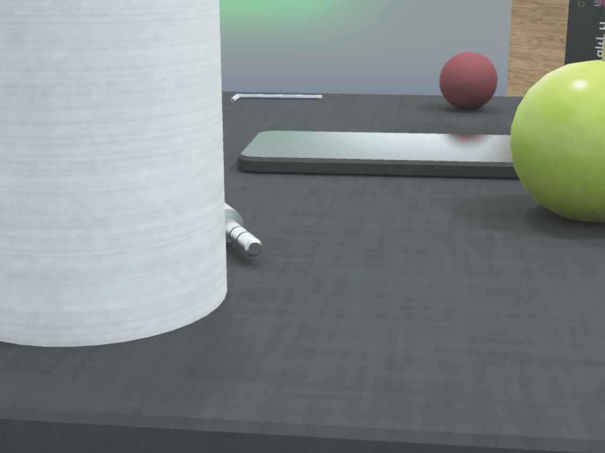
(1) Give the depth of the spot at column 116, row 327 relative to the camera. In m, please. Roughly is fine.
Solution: ~0.25 m.
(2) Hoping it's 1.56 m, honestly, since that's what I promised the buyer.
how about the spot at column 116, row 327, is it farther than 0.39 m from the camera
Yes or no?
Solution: No.
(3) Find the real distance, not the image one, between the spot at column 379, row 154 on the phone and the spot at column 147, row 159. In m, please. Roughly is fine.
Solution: ~0.22 m.
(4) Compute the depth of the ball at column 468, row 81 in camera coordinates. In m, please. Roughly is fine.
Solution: ~0.62 m.
